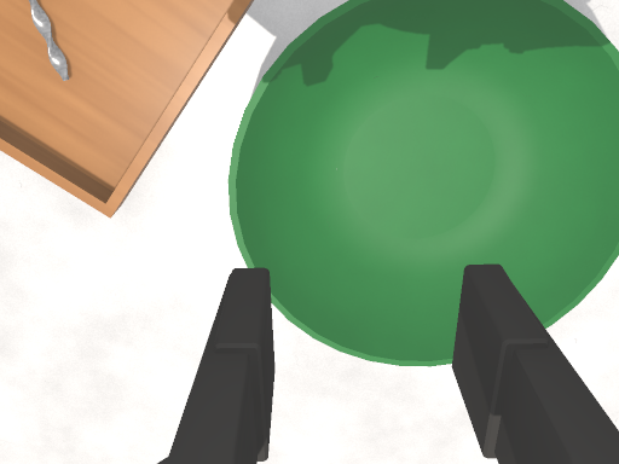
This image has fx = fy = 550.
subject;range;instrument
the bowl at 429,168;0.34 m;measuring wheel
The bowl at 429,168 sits 0.34 m from the camera.
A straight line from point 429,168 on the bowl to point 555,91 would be 0.08 m long.
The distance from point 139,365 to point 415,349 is 0.21 m.
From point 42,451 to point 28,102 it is 0.29 m.
